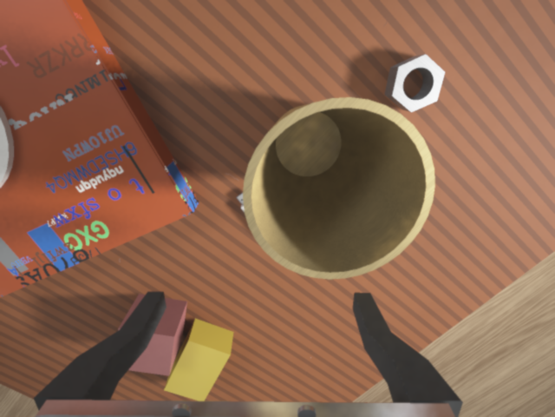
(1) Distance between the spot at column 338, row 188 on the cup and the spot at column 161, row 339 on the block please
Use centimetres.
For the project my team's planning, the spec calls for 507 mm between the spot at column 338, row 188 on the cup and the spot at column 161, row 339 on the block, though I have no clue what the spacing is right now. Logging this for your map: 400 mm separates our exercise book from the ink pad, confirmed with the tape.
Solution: about 15.1 cm
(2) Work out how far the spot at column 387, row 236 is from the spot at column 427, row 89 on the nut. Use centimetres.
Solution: about 10.6 cm
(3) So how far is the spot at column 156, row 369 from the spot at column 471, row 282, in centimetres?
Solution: about 23.8 cm
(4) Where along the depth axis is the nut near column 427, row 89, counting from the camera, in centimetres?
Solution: about 18.2 cm
